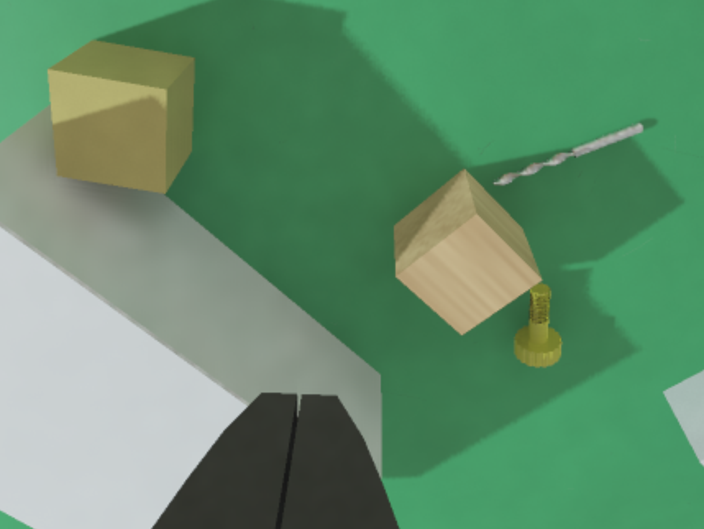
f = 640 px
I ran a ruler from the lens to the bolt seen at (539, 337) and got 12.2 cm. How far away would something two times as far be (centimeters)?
That comes to 24.4 cm.
